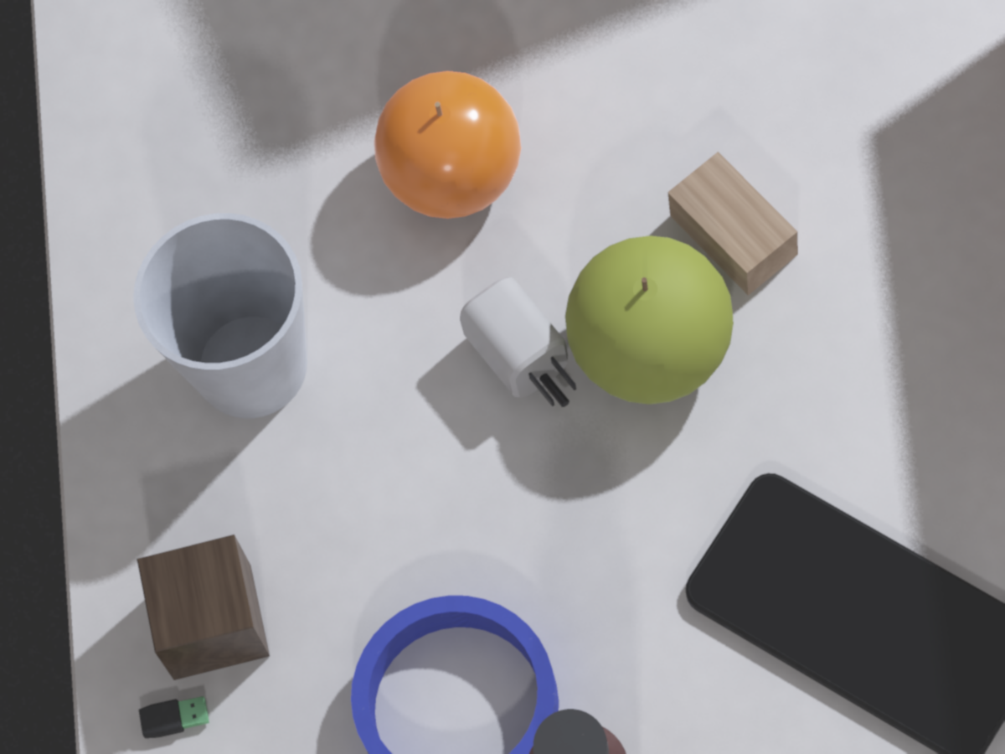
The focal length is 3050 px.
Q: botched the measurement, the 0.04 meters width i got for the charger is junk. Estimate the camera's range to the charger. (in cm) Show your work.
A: Actual size ≈ 3.5 cm
Endpoints: (494, 372), (552, 325)
Size in the image = √((552 - 494)² + (372 - 325)²) = 75 px
Distance from the camera = focal length × actual size / size in the image = 3050 × 3.5 / 75 = 142.3 cm
